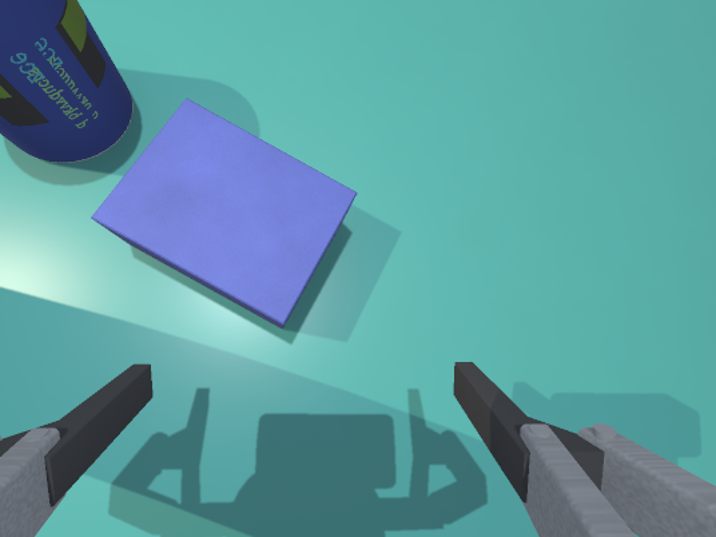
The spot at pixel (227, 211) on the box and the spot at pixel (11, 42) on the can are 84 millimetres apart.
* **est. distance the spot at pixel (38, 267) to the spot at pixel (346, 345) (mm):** 146
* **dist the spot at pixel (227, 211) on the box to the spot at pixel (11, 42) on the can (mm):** 84
